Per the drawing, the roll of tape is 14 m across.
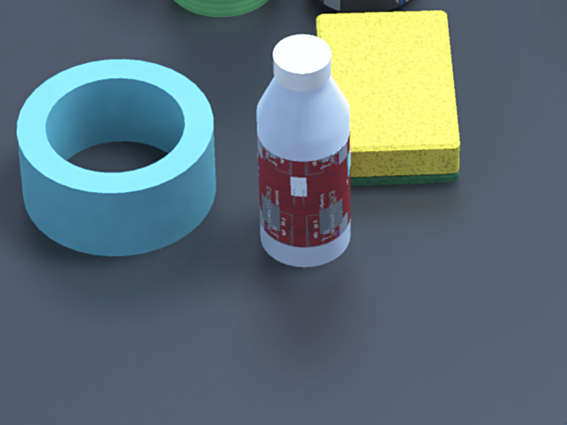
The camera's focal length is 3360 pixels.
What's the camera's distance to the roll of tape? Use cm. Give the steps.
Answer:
14 m can't be right, so I'll go by the picture.
Actual span ≈ 10.5 cm
Edge pixels: (20, 162), (214, 153)
Span in pixels = sqrt((214 - 20)^2 + (162 - 153)^2) = 194 px
Distance = focal length * actual span / span in pixels = 3360 * 10.5 / 194 = 181.9 cm
